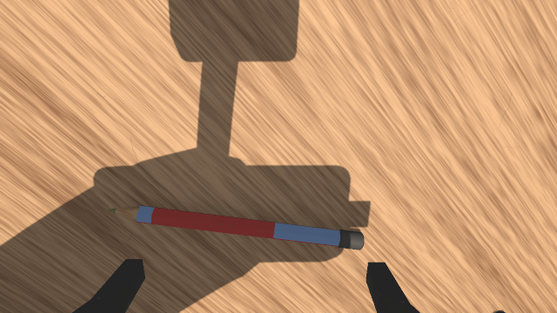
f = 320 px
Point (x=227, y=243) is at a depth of 17.7 cm.
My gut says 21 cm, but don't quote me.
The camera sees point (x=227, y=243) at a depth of 17.7 cm.
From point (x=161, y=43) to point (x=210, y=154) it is 5.5 cm.
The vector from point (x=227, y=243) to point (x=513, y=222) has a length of 15.8 cm.
